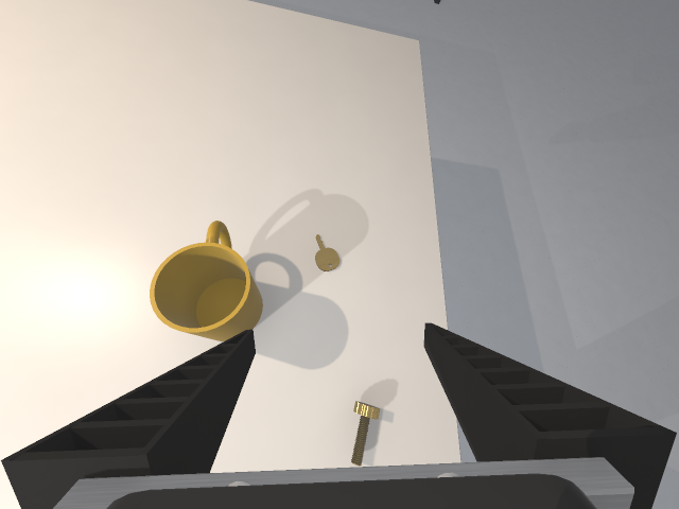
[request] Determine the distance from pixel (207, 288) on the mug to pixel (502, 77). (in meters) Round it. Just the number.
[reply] 2.12
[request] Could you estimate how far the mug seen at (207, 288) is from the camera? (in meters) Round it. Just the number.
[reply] 0.27
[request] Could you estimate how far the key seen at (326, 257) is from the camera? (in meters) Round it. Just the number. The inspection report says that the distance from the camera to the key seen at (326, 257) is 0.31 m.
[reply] 0.31
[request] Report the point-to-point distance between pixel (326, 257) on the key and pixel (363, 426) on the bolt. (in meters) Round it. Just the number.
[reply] 0.18
